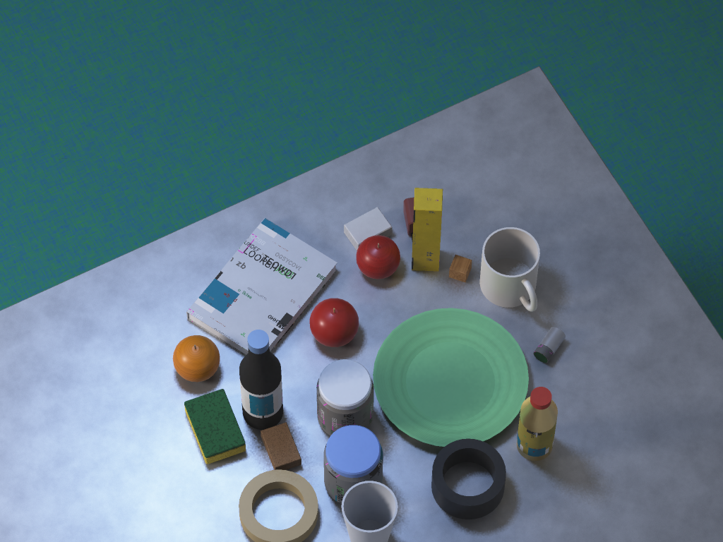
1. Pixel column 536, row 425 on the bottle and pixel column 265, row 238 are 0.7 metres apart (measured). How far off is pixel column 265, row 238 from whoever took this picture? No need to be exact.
roughly 5.4 metres
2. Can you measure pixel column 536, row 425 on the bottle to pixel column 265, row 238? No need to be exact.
0.7 metres
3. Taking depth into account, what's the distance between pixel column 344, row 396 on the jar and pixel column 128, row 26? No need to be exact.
roughly 2 metres
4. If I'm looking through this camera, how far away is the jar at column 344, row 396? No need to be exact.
roughly 5.1 metres
